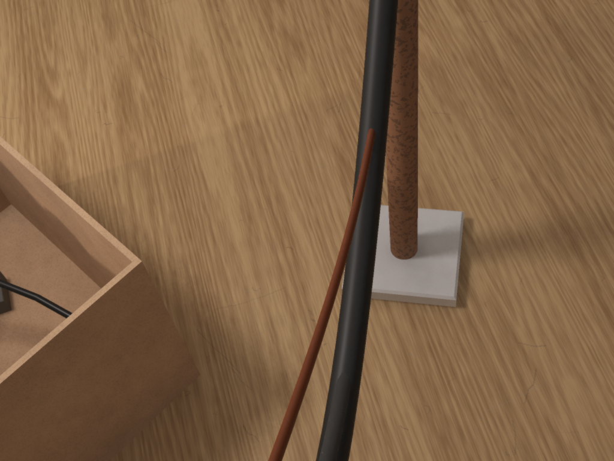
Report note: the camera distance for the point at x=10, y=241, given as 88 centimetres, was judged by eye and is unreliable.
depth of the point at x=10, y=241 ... 75 centimetres.
